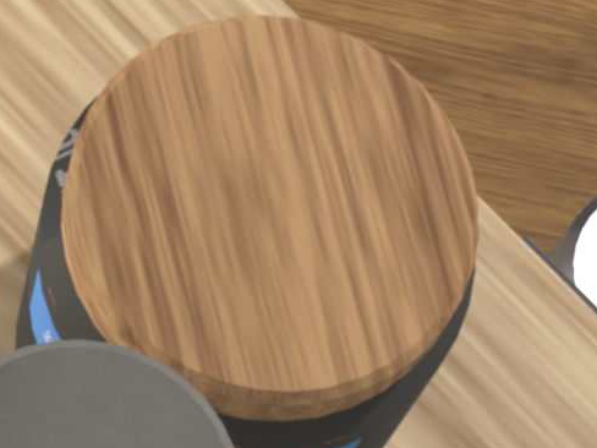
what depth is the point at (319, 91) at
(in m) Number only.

0.532

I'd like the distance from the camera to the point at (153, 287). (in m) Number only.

0.511

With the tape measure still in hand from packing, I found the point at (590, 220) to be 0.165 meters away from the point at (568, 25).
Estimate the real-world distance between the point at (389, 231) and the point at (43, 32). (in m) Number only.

0.141

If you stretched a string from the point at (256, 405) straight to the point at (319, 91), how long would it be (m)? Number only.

0.064

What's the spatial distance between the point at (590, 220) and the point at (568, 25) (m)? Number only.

0.165

